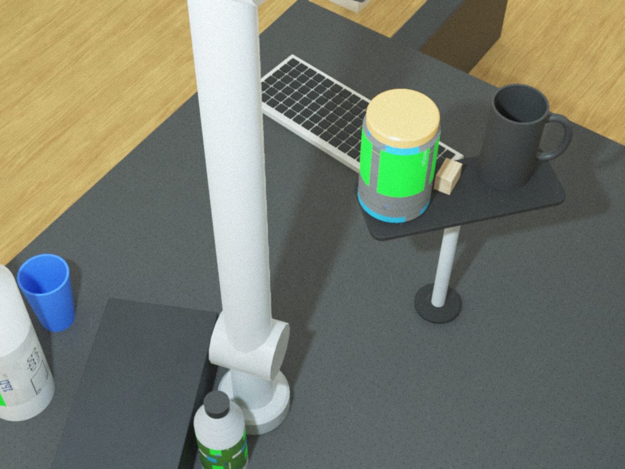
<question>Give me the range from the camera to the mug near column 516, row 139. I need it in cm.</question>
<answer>114.9</answer>
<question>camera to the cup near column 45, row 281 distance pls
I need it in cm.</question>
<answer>136.9</answer>
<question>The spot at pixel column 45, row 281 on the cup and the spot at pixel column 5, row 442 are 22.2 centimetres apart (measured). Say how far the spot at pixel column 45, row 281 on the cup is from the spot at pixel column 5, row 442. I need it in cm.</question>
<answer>22.2</answer>
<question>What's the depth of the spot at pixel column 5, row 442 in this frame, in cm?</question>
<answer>127.9</answer>
